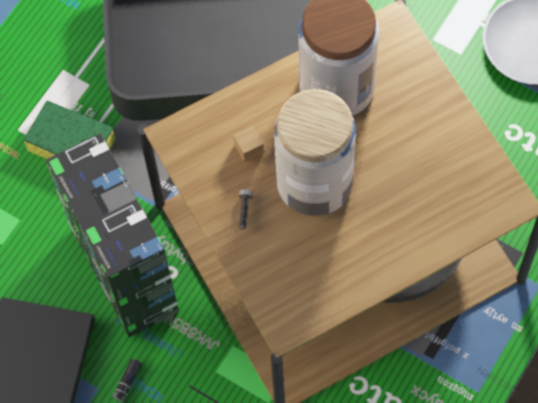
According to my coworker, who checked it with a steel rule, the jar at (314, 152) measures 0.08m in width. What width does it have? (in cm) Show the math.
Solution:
Physical span = 8.0 cm (given)
There's nothing to calculate: the width is 8.0 cm.
